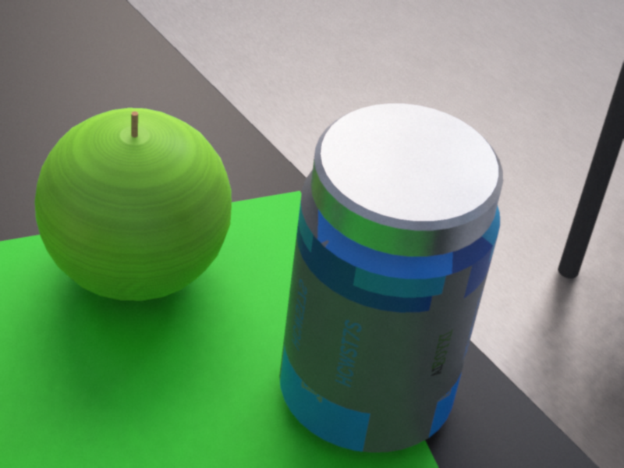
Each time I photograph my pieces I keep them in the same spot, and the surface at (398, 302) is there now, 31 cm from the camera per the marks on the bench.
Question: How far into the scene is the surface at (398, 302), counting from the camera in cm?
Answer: 31 cm.

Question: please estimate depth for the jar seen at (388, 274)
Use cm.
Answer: About 30.5 cm.

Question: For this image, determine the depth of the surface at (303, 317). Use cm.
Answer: About 33.2 cm.

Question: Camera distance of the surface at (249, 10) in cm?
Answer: About 157.2 cm.

